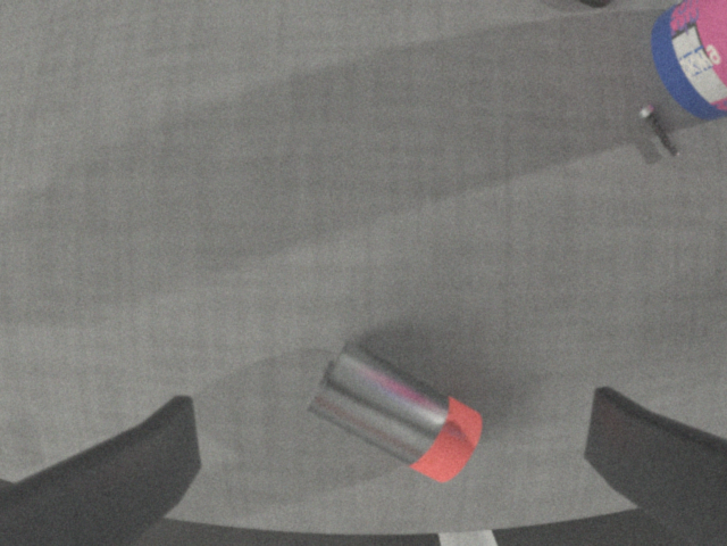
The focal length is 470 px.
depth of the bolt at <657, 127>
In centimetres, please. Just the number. 14.1
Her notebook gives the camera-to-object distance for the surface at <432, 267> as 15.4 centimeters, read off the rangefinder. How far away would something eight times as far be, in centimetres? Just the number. 123.2
